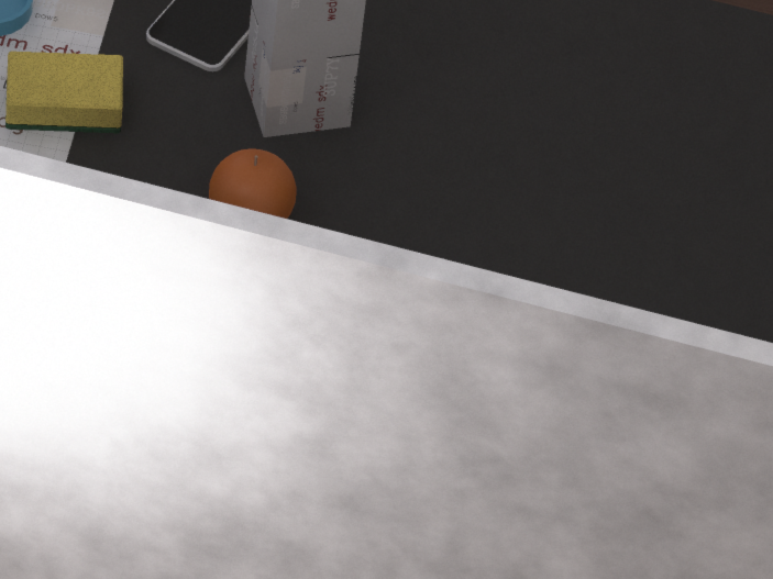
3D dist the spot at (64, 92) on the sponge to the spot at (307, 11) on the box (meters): 0.23
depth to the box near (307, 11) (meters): 3.92
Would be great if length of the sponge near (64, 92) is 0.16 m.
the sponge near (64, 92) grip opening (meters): 0.07
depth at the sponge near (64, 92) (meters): 4.01
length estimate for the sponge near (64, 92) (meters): 0.1
